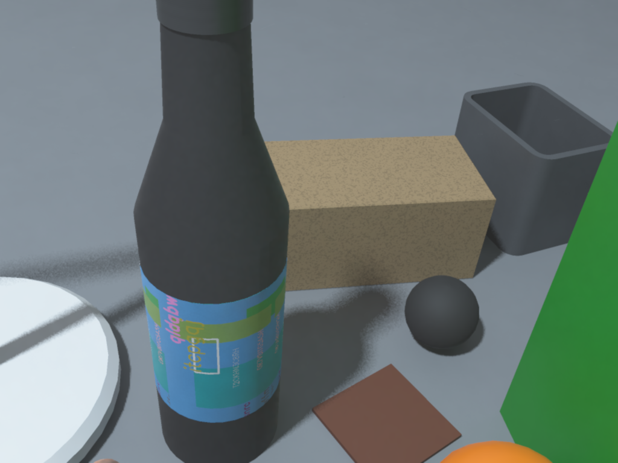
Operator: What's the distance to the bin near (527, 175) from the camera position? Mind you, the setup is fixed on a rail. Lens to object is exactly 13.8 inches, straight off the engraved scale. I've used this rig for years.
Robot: It's 13.8 inches.
